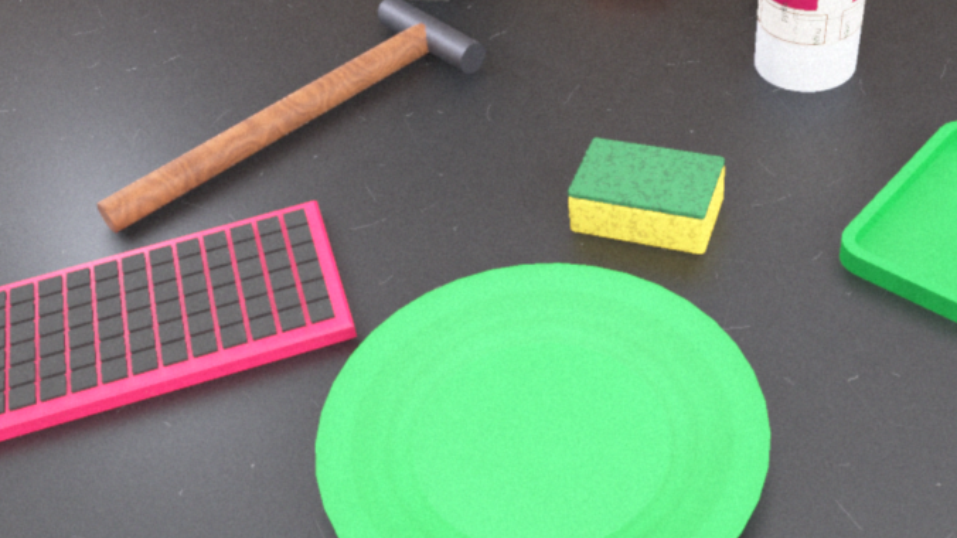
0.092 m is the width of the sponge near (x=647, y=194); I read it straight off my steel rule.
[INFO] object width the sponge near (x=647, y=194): 0.092 m.
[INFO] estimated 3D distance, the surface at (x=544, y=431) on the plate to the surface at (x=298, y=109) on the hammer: 0.494 m.
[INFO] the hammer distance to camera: 1.239 m.
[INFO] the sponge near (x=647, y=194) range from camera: 1.048 m.
